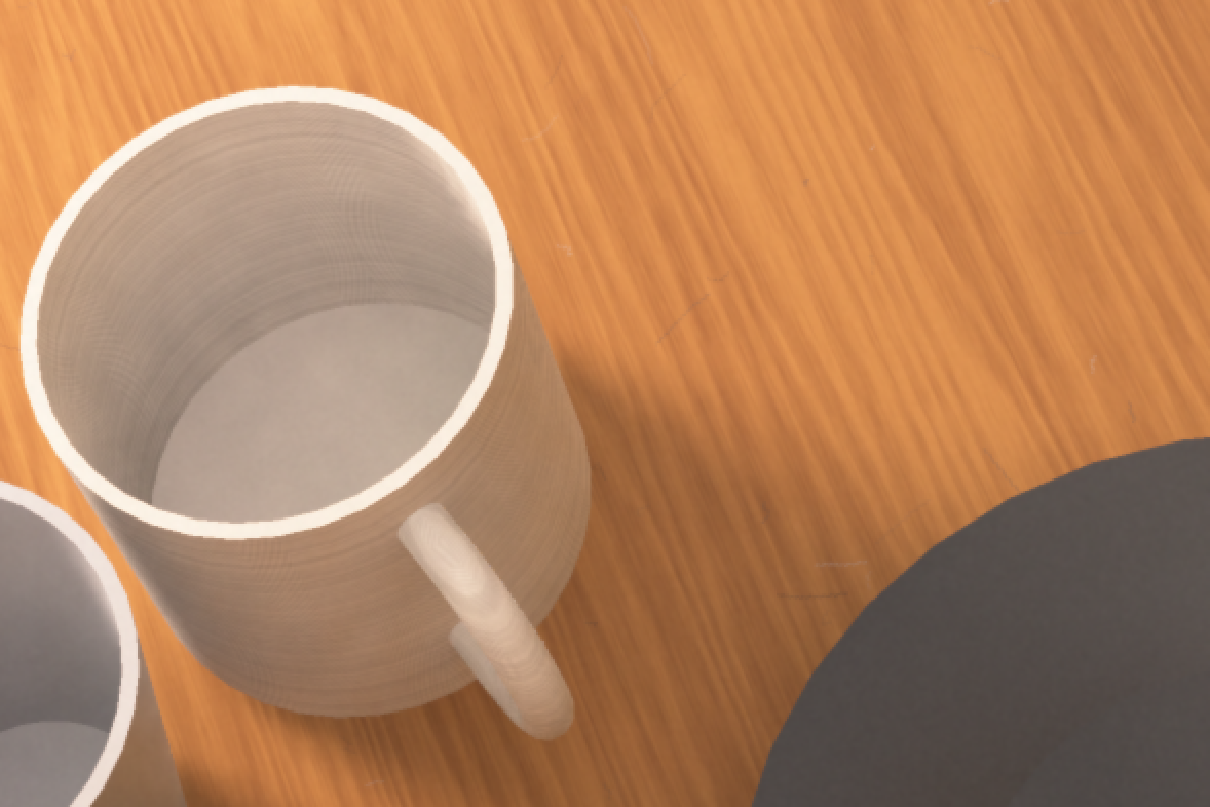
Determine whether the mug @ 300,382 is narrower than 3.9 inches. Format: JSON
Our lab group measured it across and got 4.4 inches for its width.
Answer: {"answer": false}
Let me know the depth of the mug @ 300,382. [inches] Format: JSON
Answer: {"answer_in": 41.2}
